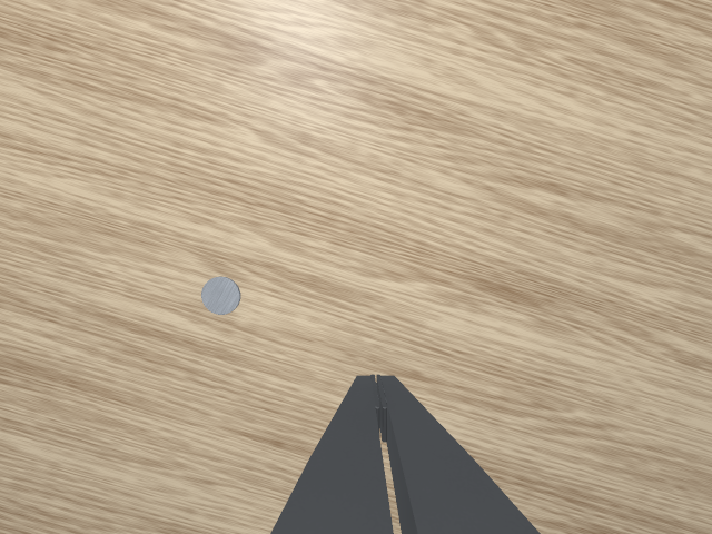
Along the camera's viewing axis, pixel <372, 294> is 0.163 meters out.
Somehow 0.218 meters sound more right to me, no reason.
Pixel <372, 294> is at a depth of 0.163 meters.
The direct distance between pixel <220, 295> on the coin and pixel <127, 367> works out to 0.076 meters.
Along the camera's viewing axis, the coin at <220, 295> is 0.162 meters out.
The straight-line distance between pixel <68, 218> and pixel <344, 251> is 0.165 meters.
